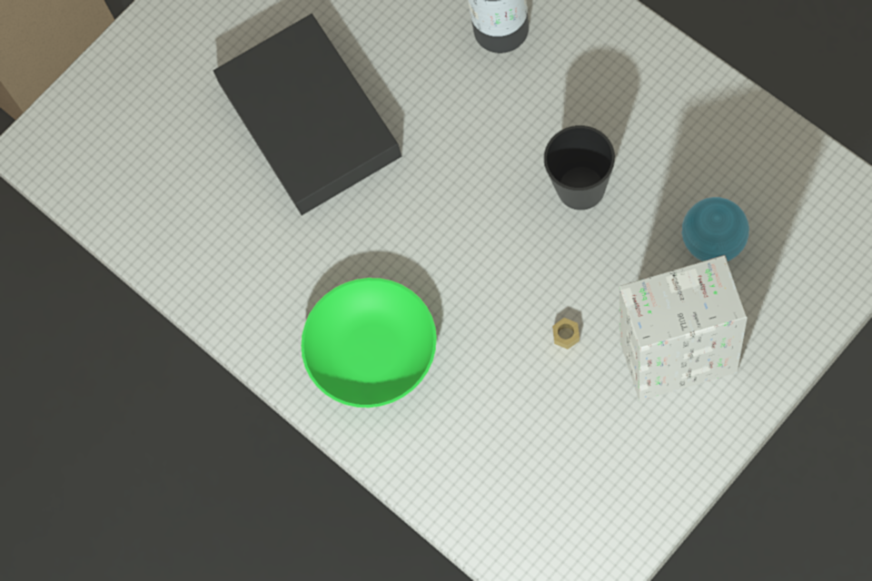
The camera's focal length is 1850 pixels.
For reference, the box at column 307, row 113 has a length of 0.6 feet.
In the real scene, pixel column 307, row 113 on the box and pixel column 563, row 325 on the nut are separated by 1.1 feet, point to point.
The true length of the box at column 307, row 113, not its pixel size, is 0.6 feet.
